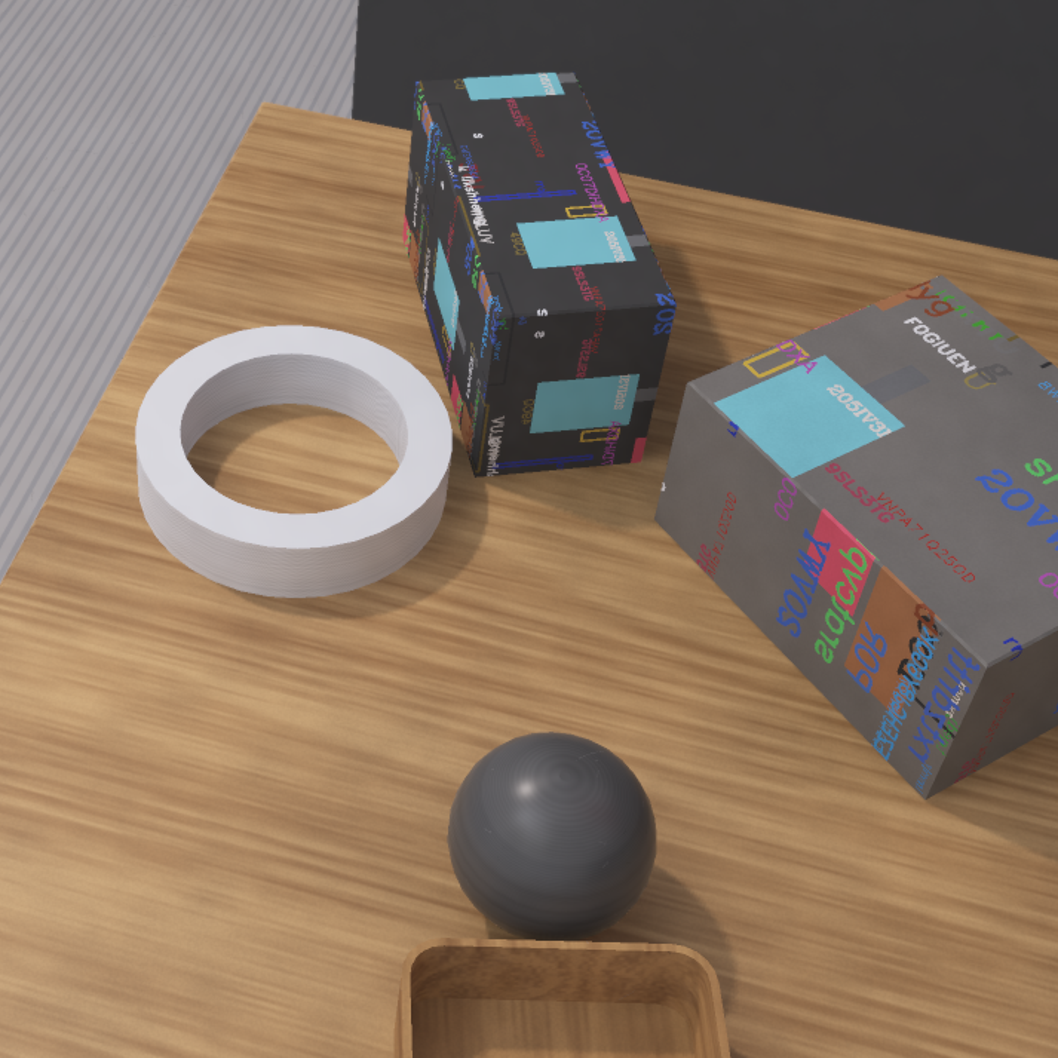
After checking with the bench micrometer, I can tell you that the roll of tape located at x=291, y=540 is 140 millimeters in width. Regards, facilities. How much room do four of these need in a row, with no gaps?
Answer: 560 millimeters
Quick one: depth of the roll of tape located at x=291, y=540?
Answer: About 812 millimeters
